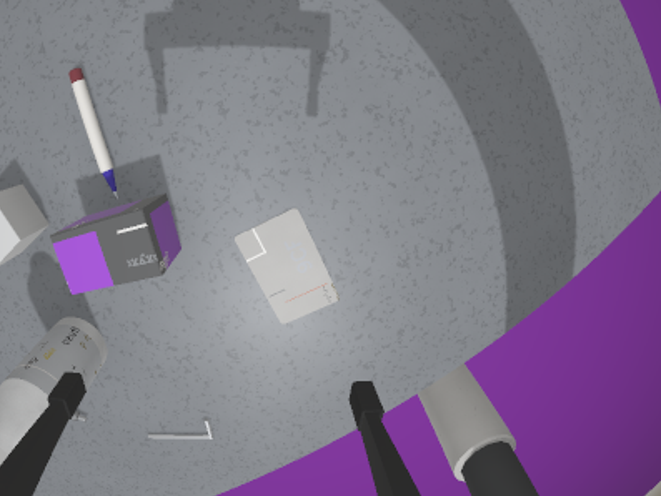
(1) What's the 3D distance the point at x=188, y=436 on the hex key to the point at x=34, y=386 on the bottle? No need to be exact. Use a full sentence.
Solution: The straight-line distance between the point at x=188, y=436 on the hex key and the point at x=34, y=386 on the bottle is 0.19 m.
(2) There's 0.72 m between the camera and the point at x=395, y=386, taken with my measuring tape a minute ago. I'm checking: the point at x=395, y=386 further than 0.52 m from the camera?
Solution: yes
